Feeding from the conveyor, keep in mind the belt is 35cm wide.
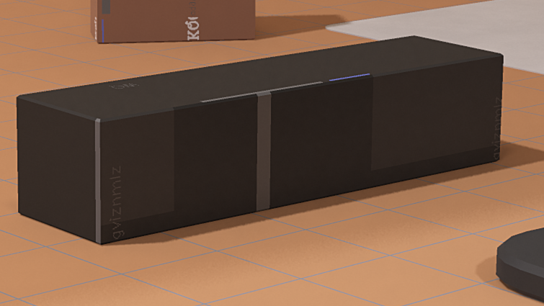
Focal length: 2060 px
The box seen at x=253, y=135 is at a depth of 67.7cm.
